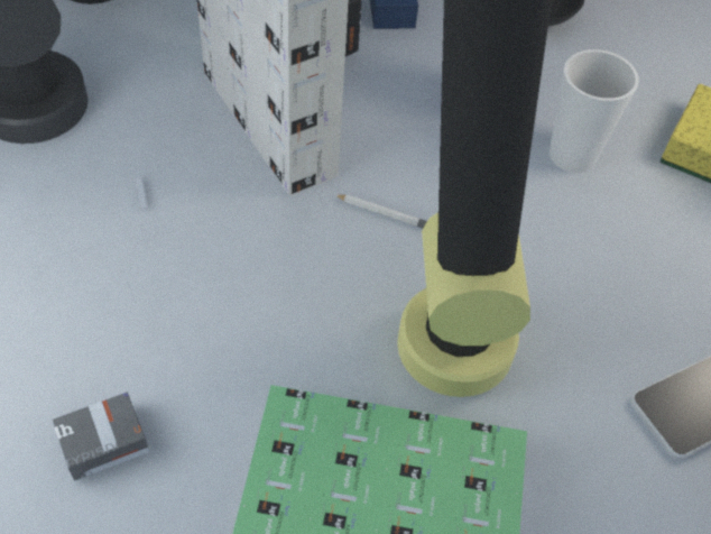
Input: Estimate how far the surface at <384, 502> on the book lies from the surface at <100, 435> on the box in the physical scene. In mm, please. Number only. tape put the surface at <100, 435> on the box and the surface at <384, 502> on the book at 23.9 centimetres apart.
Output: 239
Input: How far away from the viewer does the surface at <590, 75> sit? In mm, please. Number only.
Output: 962
